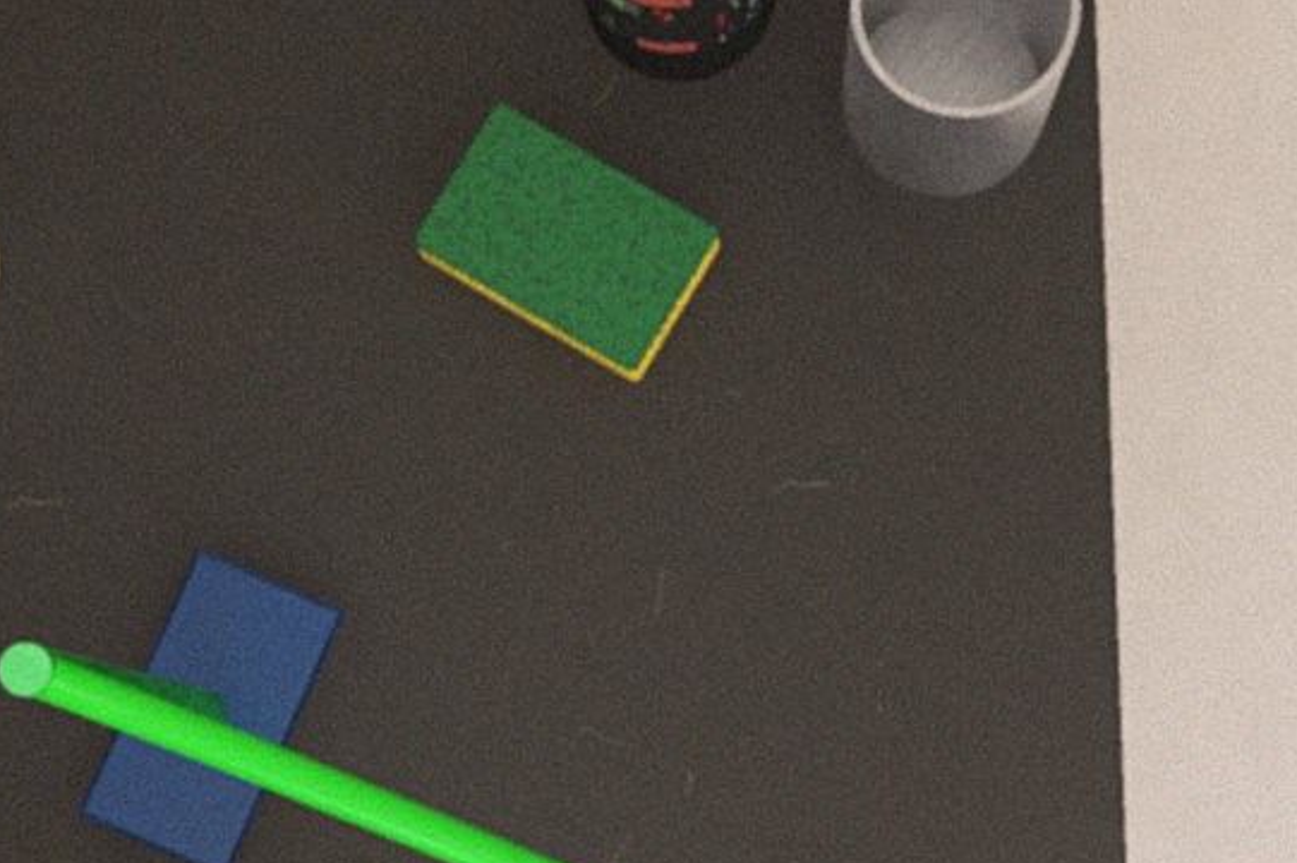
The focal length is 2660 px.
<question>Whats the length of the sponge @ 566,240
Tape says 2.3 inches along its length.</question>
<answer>2.3 inches</answer>
